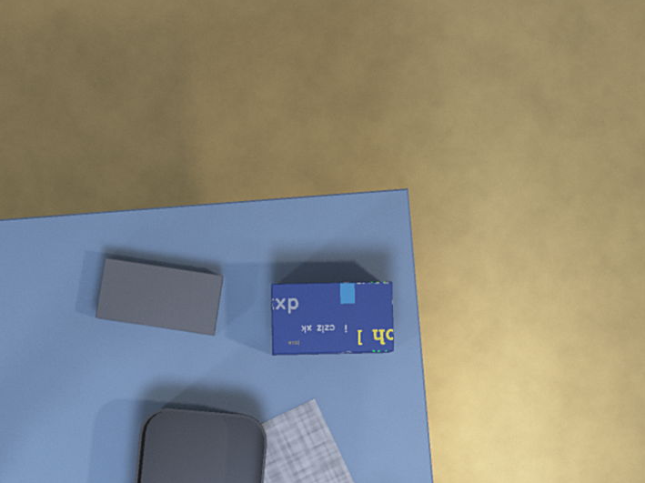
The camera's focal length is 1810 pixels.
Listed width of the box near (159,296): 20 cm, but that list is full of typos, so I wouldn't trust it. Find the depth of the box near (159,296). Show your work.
Real span ≈ 5.9 cm
Edges: (155, 327), (164, 267)
Apparent span = sqrt((164 - 155)^2 + (327 - 267)^2) = 61 px
Distance from the camera = focal length * real span / apparent span = 1810 * 5.9 / 61 = 175.1 cm
